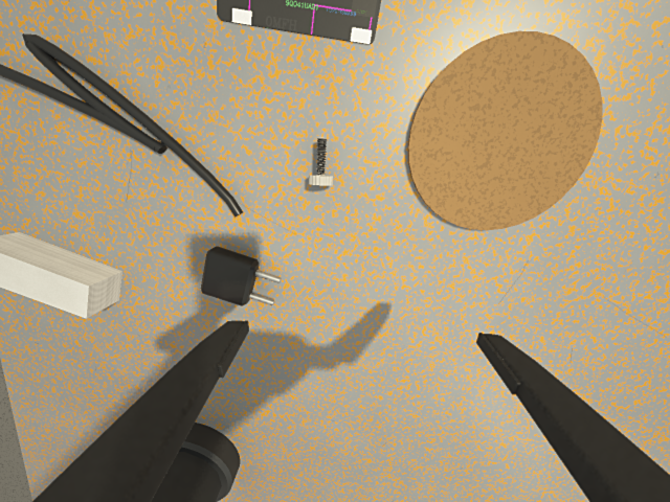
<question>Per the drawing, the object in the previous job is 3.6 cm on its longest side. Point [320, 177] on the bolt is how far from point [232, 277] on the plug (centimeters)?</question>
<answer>8.9 cm</answer>
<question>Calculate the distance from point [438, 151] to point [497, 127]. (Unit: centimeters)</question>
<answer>3.3 cm</answer>
